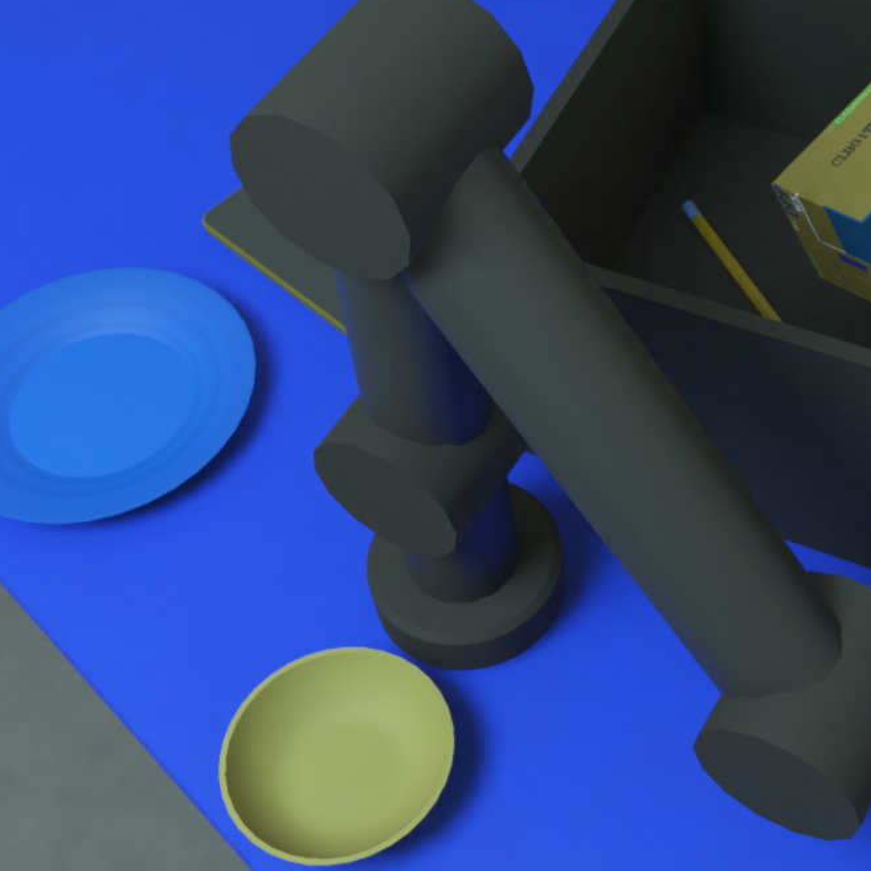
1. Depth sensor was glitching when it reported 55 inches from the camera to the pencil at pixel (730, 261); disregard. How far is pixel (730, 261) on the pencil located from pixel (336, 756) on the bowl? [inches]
14.8 inches
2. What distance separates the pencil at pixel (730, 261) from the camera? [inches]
40.3 inches
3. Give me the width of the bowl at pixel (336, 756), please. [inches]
4.4 inches
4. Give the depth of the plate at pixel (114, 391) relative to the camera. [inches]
38.7 inches
